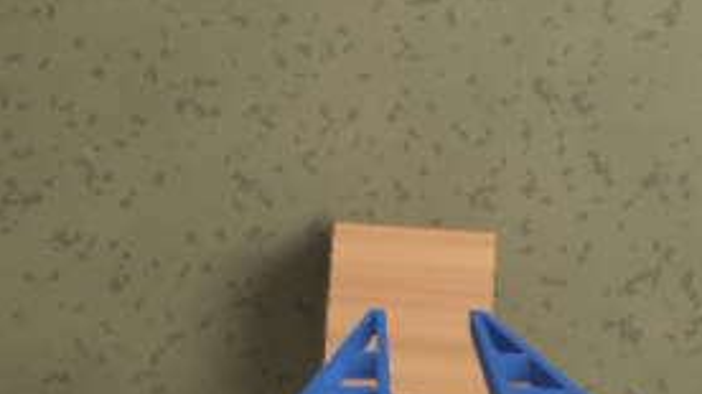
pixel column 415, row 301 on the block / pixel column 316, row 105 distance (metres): 0.09
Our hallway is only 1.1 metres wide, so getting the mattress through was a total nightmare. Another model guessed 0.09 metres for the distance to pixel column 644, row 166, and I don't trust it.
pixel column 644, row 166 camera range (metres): 0.27
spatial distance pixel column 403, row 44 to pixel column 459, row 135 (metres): 0.04
